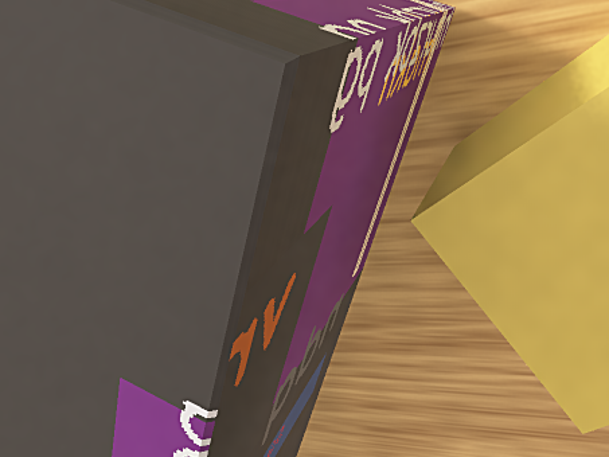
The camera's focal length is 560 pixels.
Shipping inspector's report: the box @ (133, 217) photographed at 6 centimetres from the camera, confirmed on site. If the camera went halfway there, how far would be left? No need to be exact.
3 centimetres
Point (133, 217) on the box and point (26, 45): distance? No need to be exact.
approx. 2 centimetres
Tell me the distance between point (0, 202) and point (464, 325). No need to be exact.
approx. 12 centimetres
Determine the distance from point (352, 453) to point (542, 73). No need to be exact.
approx. 13 centimetres
